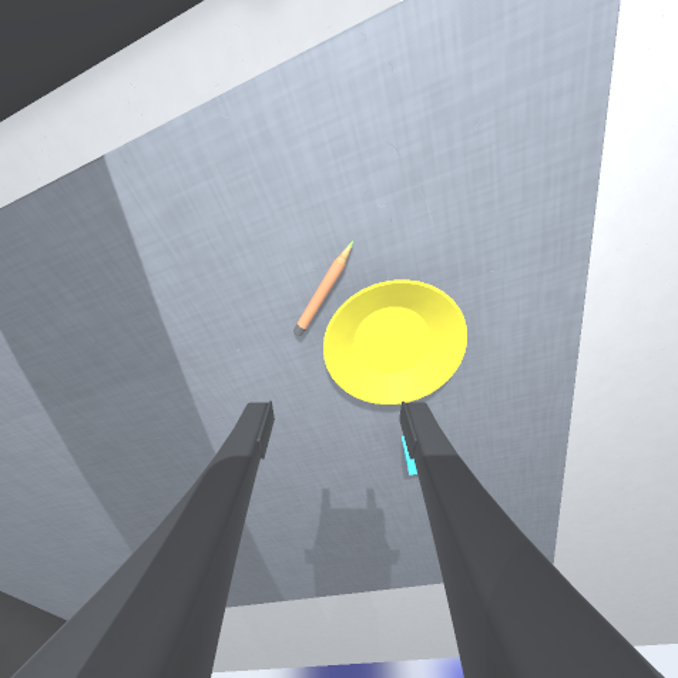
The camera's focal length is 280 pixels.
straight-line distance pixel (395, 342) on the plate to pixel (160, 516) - 51.4cm
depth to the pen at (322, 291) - 26.3cm
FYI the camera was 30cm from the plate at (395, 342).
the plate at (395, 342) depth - 30cm
